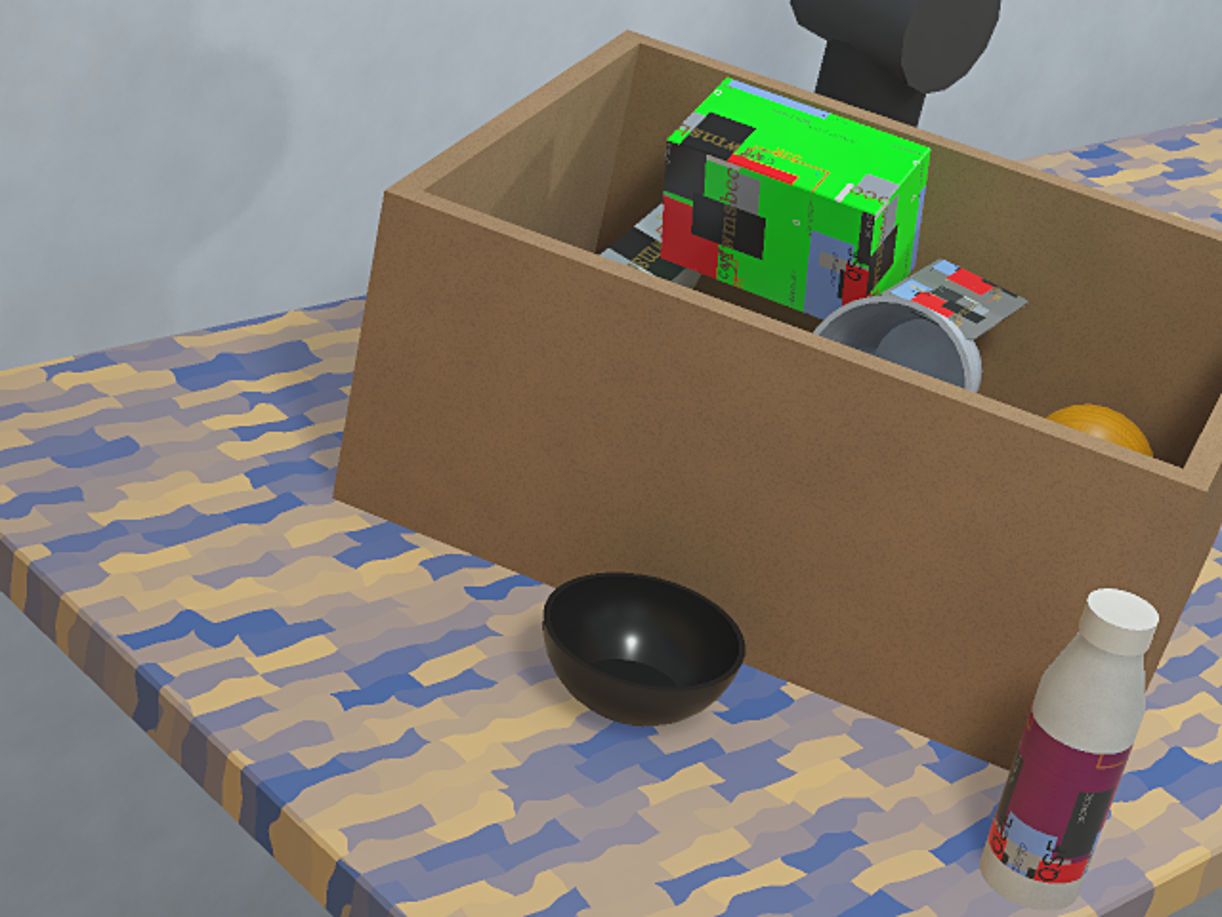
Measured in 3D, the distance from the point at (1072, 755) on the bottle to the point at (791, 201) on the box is 0.37 m.
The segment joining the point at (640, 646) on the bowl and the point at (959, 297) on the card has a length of 0.277 m.
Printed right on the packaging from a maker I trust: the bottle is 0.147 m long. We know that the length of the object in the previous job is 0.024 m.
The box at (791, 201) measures 0.142 m across.
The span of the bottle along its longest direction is 0.147 m.
